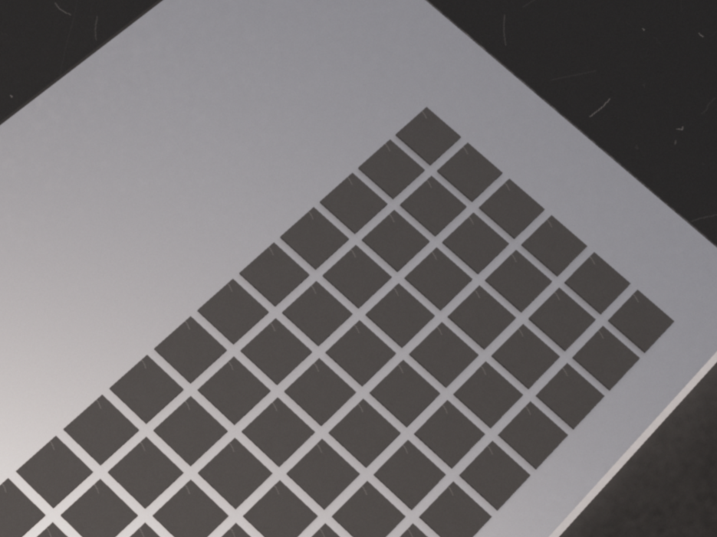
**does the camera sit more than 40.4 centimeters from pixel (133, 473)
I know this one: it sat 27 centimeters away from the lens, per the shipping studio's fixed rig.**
No.

